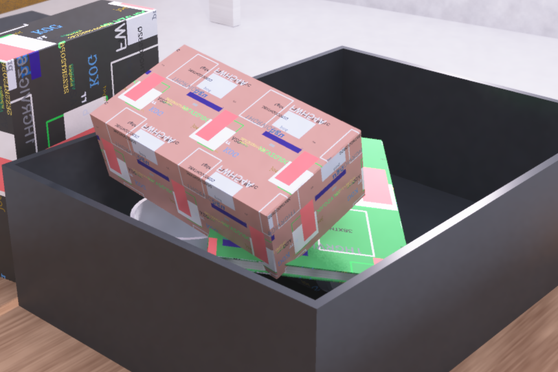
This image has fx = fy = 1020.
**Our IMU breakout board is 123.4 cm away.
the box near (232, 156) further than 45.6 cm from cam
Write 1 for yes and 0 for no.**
1

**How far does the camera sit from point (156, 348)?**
The depth is 68.7 cm.

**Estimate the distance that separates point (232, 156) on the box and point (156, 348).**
Around 13.9 cm, point to point.

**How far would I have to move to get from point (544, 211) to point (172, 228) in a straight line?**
Around 28.6 cm.

